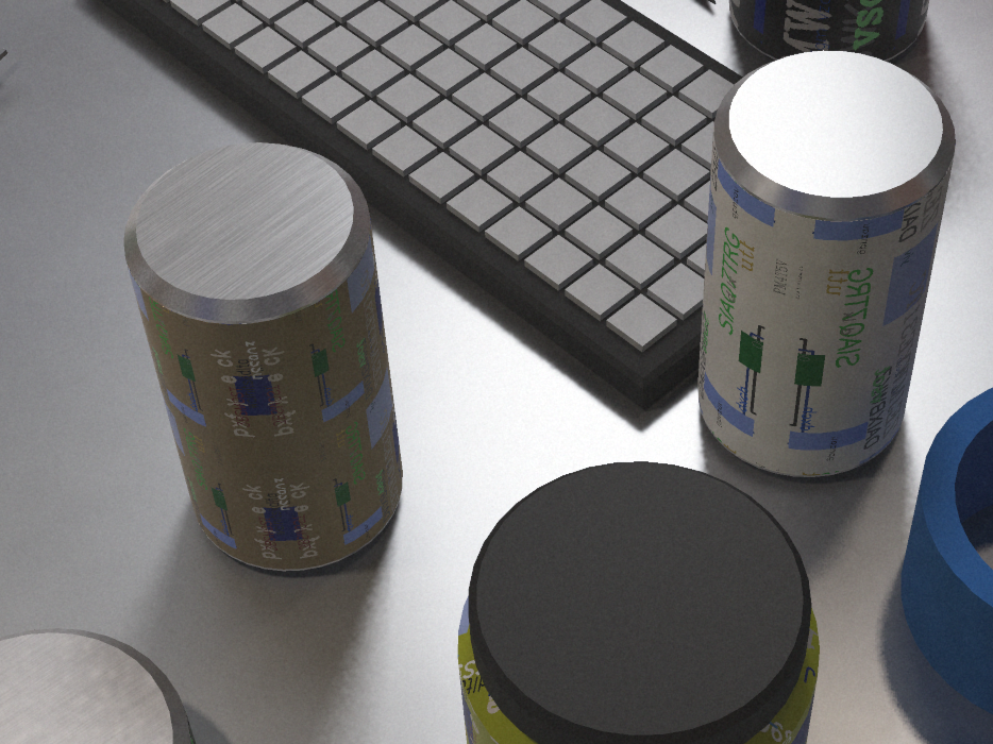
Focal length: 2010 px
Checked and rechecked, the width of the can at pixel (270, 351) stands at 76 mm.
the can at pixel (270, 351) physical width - 76 mm
